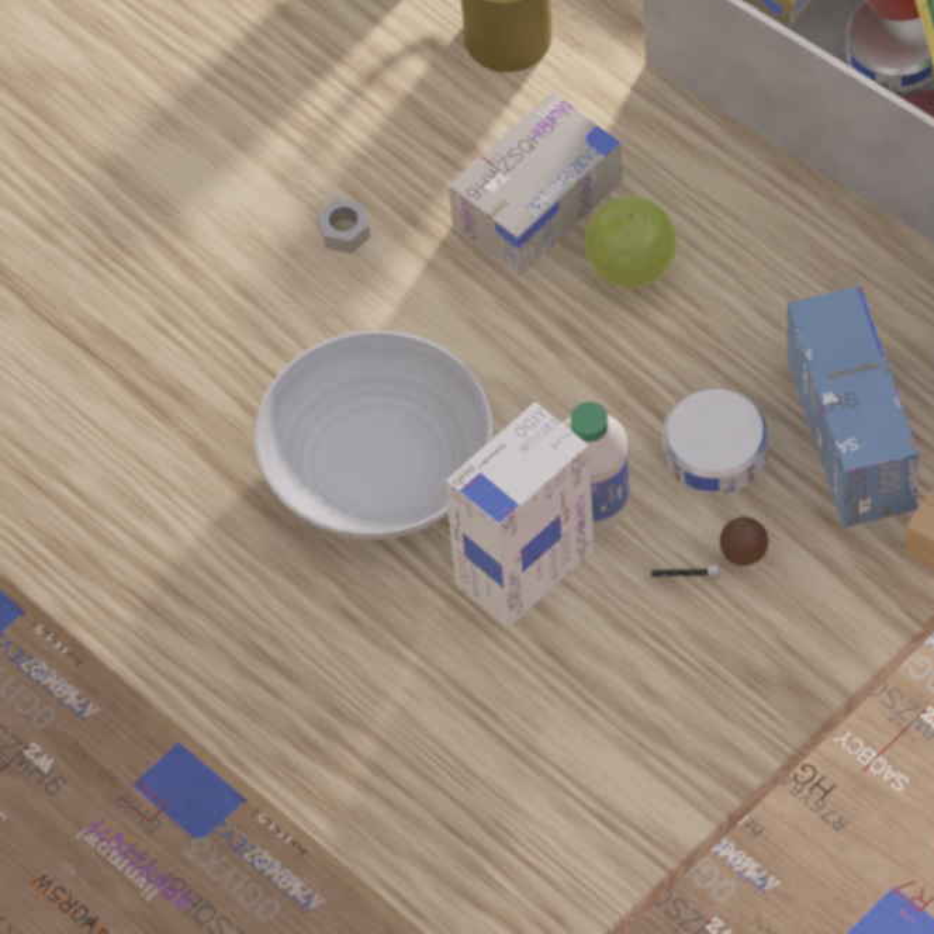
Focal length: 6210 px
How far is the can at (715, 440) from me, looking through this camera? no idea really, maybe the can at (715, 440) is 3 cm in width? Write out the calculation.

True size ≈ 8.4 cm
Edge pixels: (663, 441), (767, 441)
Size in pixels = 767 − 663 = 104 px
Depth = focal length × true size ÷ size in pixels = 6210 × 8.4 ÷ 104 = 501.6 cm
